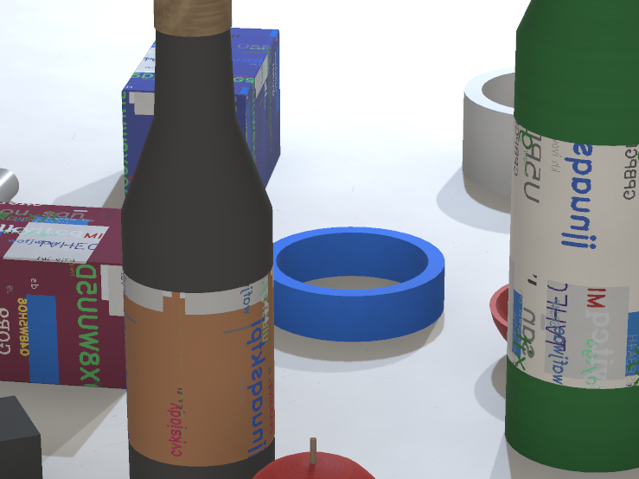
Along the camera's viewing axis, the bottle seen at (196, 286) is 98.2 cm out.
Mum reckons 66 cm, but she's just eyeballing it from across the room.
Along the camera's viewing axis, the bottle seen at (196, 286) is 98.2 cm out.
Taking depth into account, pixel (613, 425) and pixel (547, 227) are 9.4 cm apart.
